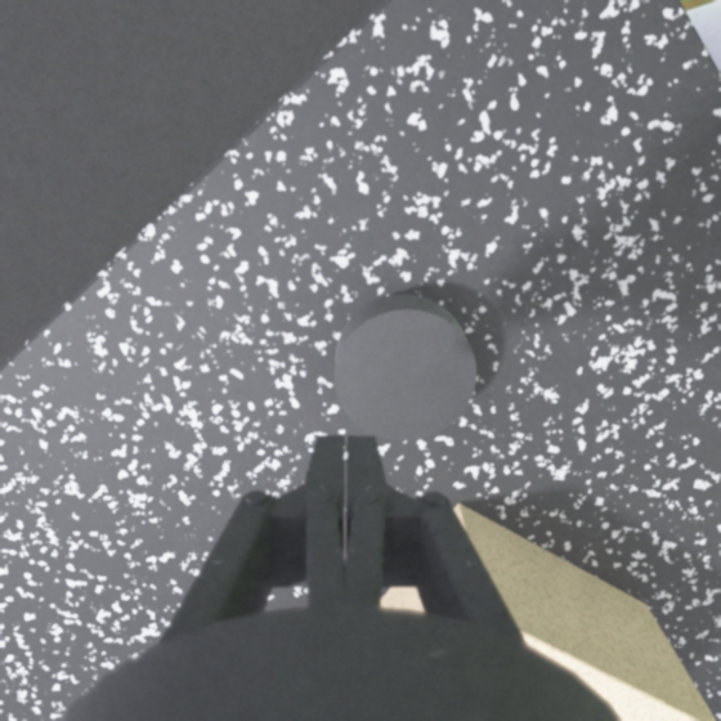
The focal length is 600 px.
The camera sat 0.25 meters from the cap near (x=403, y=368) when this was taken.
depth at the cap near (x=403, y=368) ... 0.25 meters.
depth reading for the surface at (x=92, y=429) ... 0.286 meters.
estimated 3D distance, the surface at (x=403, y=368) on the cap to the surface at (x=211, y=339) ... 0.088 meters.
